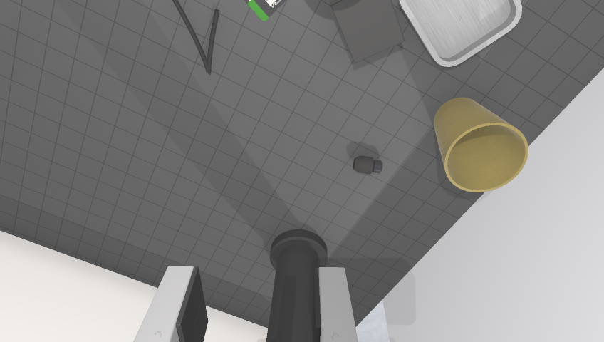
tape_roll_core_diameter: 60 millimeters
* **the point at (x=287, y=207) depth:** 588 millimeters
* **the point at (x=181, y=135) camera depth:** 532 millimeters
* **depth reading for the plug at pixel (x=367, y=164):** 520 millimeters
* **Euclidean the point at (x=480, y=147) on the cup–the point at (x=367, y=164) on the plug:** 137 millimeters
